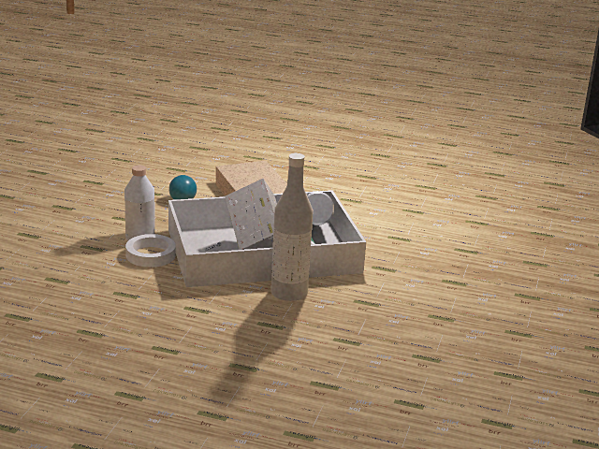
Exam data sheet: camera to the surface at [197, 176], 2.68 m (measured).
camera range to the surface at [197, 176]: 2.68 m
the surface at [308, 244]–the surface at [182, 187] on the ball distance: 0.49 m
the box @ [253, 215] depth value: 2.25 m
